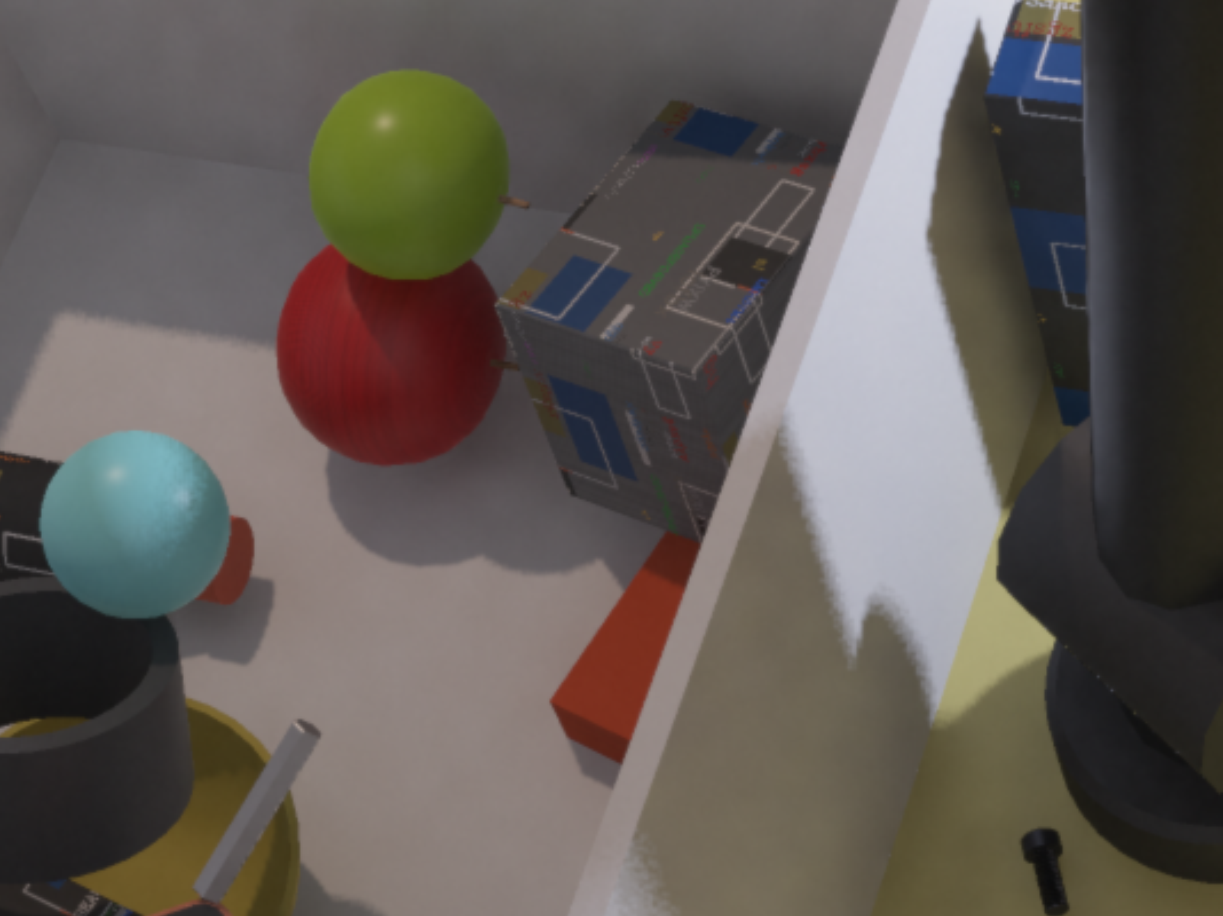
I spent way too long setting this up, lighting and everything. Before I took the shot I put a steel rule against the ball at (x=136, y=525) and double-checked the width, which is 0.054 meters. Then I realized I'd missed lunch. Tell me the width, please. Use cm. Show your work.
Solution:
Actual size = 5.4 cm (given)
So the width is 5.4 cm.
